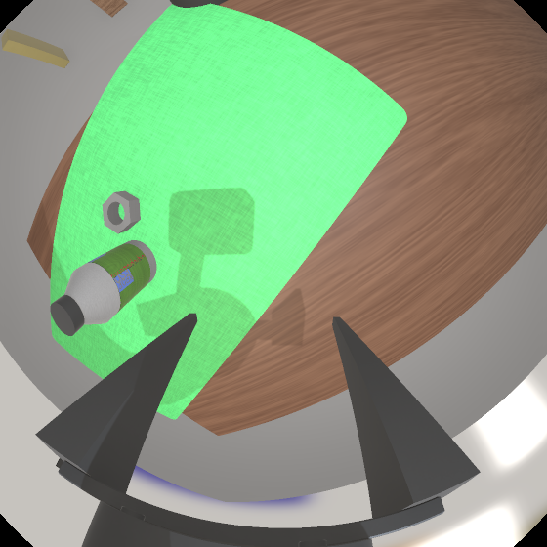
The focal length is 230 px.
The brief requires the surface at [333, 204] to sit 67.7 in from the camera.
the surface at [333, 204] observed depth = 8.2 in
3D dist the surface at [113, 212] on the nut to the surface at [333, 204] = 9.2 in
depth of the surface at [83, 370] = 59.1 in
